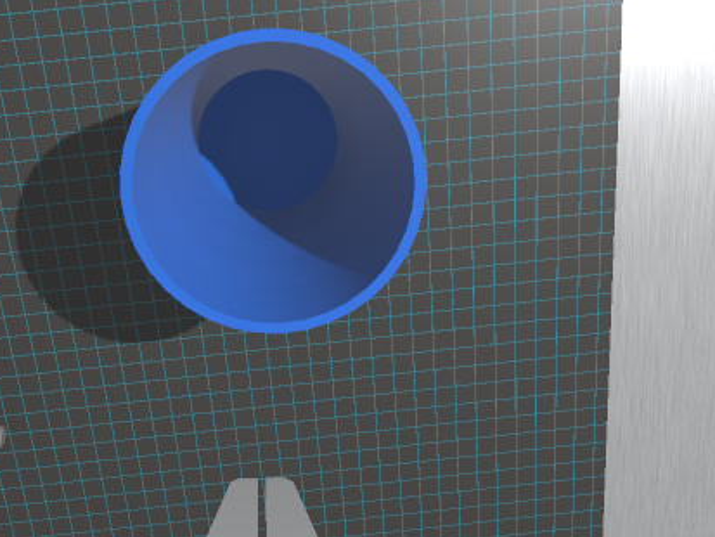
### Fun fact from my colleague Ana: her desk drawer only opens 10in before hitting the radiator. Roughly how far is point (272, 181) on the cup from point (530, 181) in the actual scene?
3.7in

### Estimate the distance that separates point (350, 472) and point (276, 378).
2.1in

